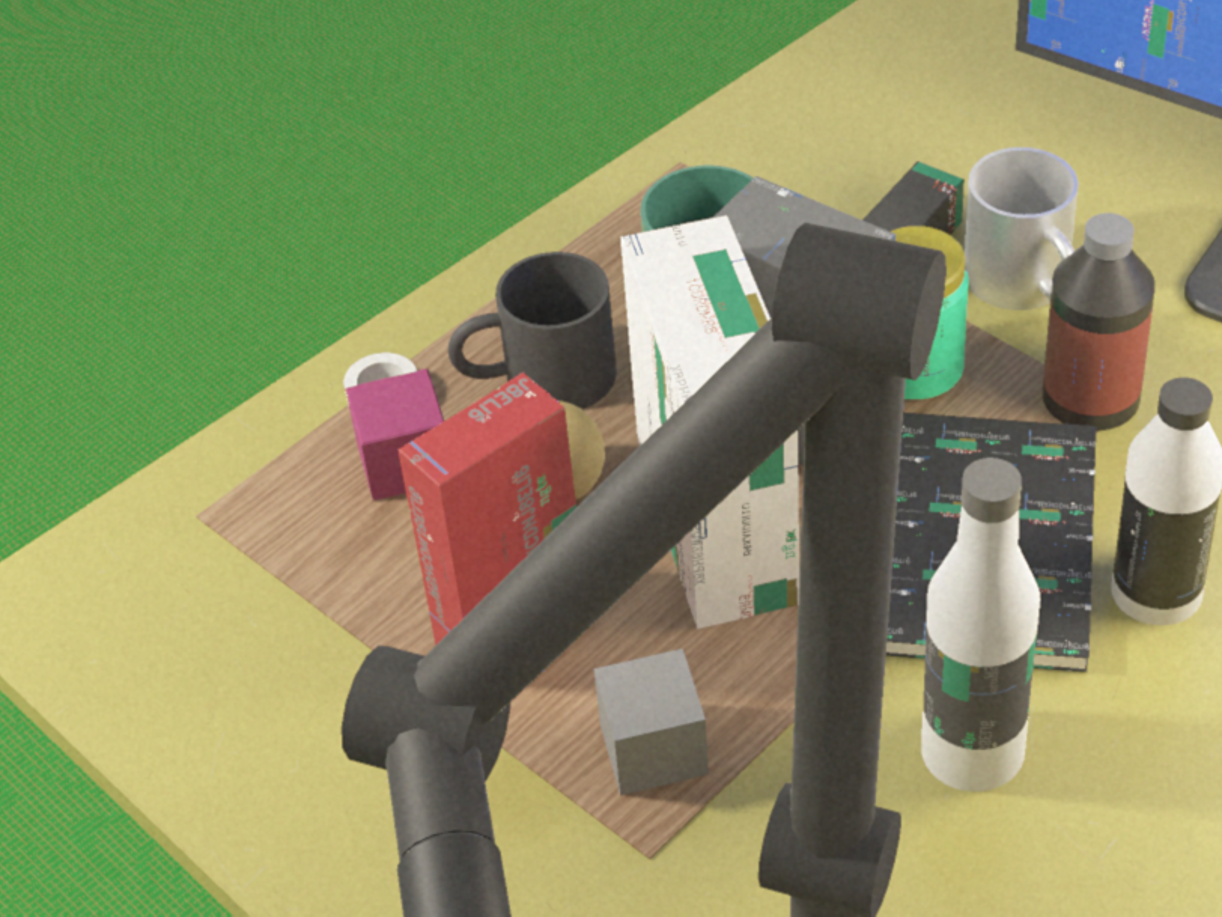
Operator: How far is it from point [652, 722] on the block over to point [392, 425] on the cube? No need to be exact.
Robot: 0.3 meters
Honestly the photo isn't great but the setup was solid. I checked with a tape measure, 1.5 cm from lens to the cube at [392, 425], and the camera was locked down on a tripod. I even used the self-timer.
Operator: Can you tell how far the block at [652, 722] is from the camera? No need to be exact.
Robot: 1.3 meters
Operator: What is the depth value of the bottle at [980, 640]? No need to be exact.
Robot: 1.2 meters
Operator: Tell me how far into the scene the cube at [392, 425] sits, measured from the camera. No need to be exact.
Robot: 1.5 cm can't be right. It looks like about 1.5 meters.
